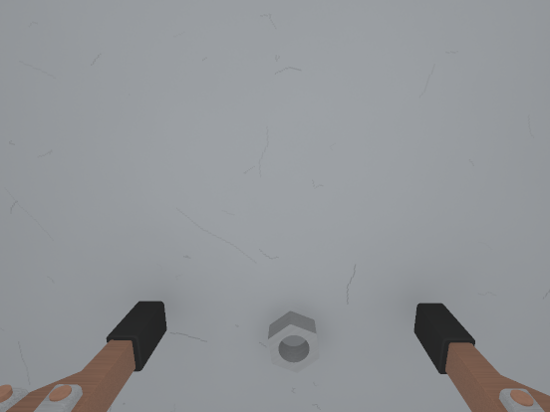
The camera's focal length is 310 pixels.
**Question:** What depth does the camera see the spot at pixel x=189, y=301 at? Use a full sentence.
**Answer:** Along the camera's viewing axis, the spot at pixel x=189, y=301 is 5.2 inches out.

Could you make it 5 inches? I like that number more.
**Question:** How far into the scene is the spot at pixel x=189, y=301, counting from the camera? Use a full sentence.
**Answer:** Measured from the camera, the spot at pixel x=189, y=301 is 5.2 inches away.

